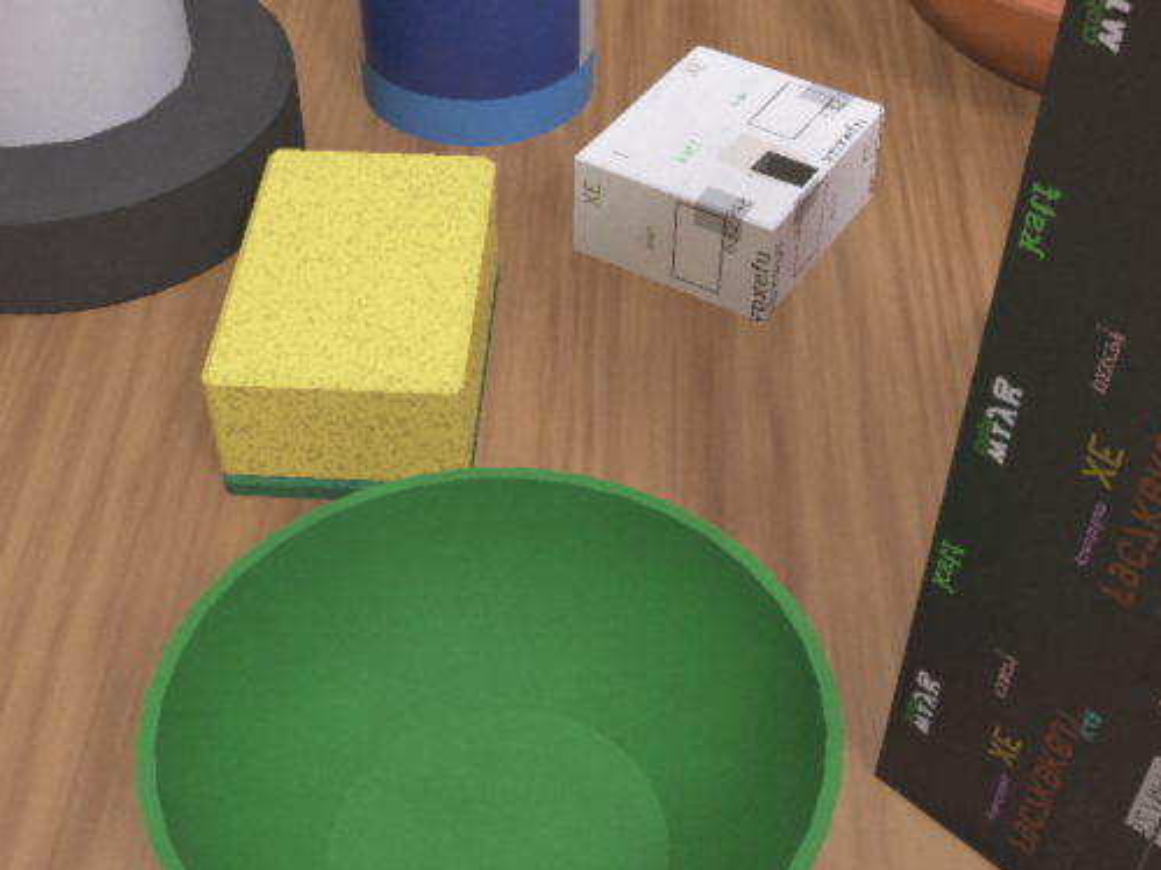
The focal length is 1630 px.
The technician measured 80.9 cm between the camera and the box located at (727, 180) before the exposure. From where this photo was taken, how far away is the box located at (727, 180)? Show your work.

Depth ~ 80.9 cm (from the question)
Answer: 80.9 cm
